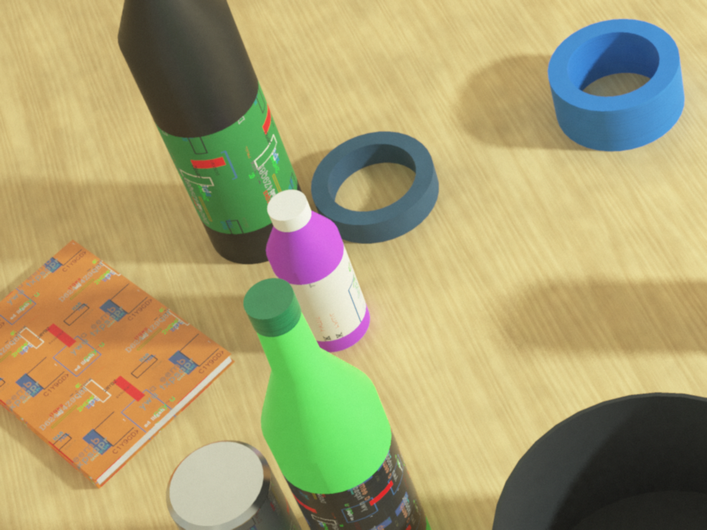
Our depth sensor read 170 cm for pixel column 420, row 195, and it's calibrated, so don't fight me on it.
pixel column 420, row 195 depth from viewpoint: 170 cm
